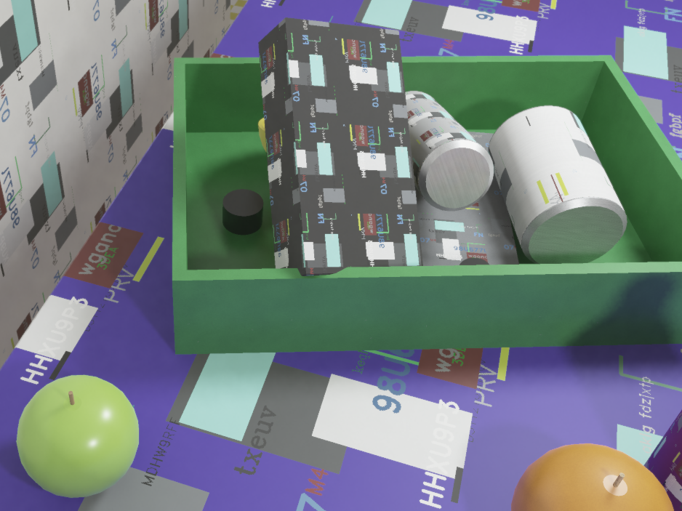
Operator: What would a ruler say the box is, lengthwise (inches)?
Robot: The overall length of the box works out to 6.6 in.
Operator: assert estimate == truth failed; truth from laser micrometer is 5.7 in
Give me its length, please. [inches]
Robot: The span of the box along its longest direction is 5.7 in.
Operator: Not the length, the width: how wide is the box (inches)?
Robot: The box has a width of 3.4 in.
